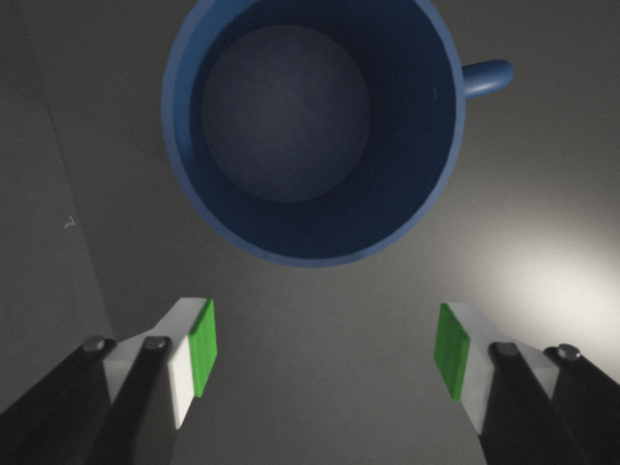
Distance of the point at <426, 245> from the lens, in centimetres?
approximately 23 cm
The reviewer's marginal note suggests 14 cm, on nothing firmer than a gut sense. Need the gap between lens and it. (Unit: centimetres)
approximately 23 cm
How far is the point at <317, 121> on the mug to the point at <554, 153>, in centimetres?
approximately 14.4 cm
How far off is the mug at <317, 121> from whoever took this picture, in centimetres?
approximately 19.3 cm
